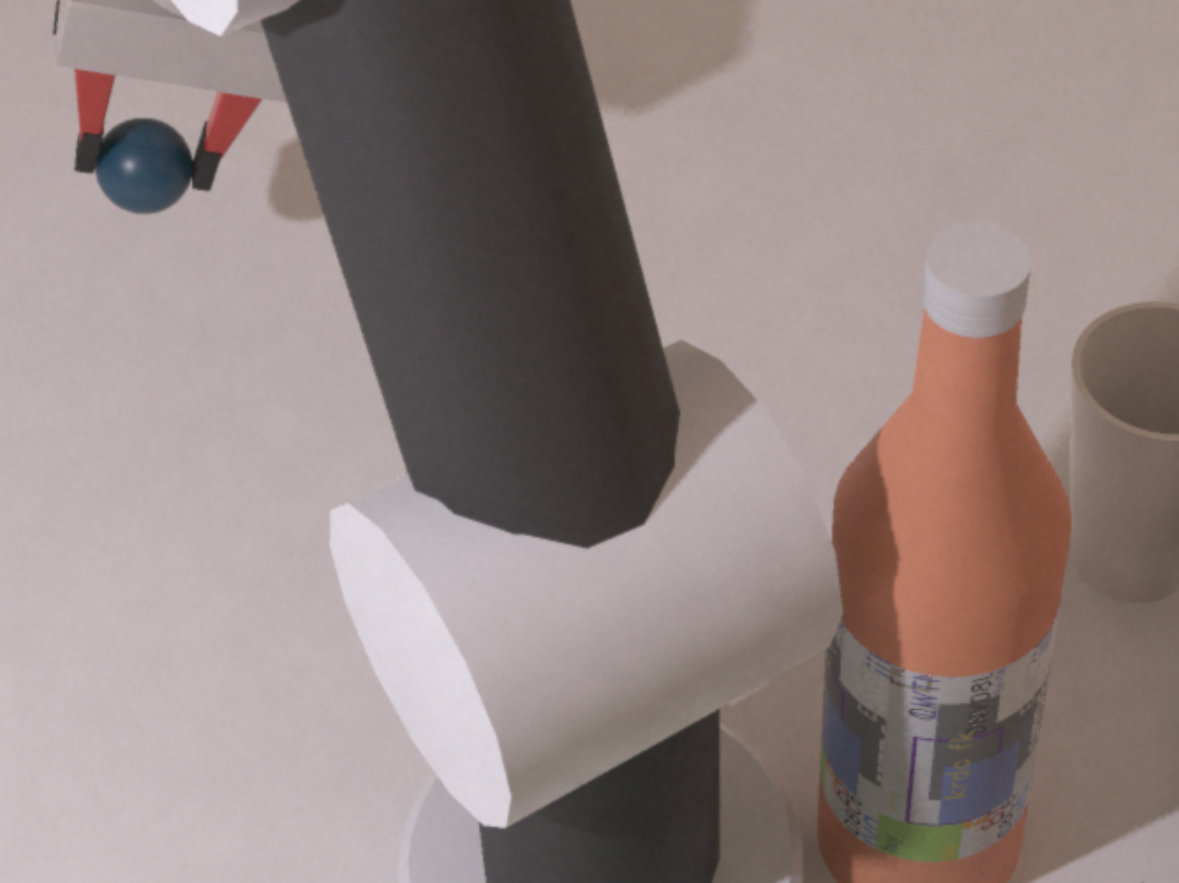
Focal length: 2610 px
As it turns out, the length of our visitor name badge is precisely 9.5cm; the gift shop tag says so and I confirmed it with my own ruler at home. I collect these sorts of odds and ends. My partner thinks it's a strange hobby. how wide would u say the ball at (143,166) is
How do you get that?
Depth ≈ 105.8 cm
Endpoints: (98, 153), (190, 178)
Size in the image = √((190 - 98)² + (178 - 153)²) = 95 px
Physical size = depth × size in the image / focal length = 105.8 × 95 / 2610 = 3.9 cm
